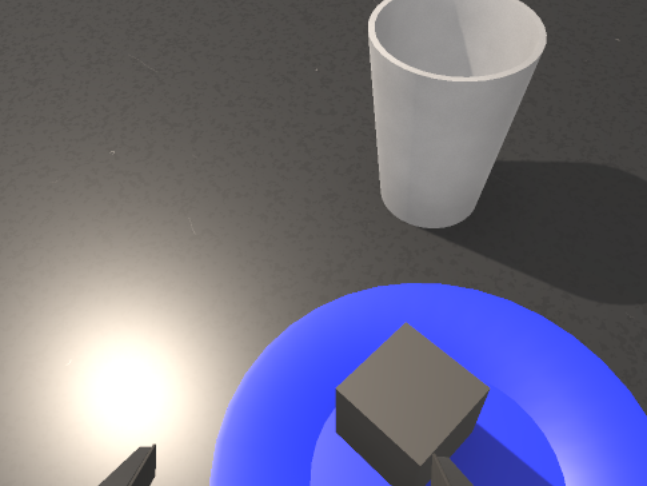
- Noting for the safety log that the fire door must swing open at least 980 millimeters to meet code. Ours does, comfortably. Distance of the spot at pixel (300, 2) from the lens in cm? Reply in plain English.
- In camera coordinates, the spot at pixel (300, 2) has a depth of 49.4 cm.
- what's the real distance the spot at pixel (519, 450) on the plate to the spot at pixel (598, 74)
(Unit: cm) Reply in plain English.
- As the crow flies, the spot at pixel (519, 450) on the plate to the spot at pixel (598, 74) is 28 cm.
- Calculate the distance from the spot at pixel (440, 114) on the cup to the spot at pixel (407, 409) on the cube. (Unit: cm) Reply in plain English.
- The distance from the spot at pixel (440, 114) on the cup to the spot at pixel (407, 409) on the cube is 12.5 cm.
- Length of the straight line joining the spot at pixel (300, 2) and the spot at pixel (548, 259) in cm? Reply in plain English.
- From the spot at pixel (300, 2) to the spot at pixel (548, 259) it is 29.1 cm.
